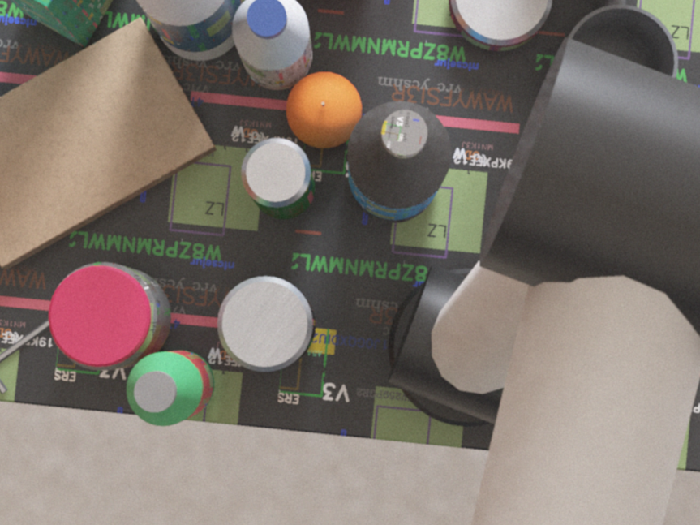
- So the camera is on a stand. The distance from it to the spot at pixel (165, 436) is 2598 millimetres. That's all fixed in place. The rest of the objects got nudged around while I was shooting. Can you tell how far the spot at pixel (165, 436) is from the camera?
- It's 2598 millimetres away.
